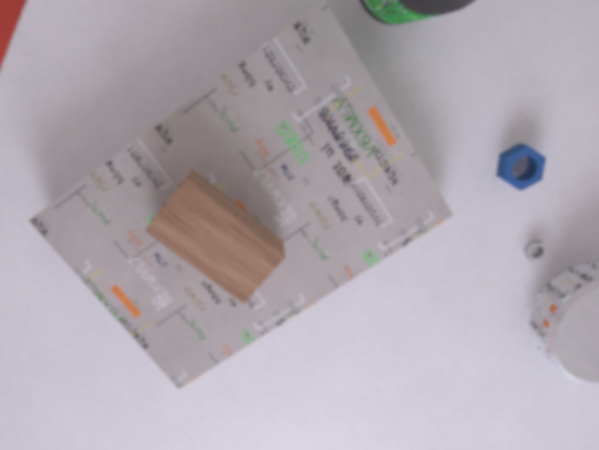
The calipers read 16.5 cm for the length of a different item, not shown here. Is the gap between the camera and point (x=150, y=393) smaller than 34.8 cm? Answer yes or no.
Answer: No.
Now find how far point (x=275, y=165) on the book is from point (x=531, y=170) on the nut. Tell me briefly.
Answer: My estimate is 17.3 cm.
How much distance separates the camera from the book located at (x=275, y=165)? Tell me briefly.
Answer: Close to 34.5 cm.
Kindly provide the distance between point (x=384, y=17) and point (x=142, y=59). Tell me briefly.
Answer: Straight line: 14.8 cm.
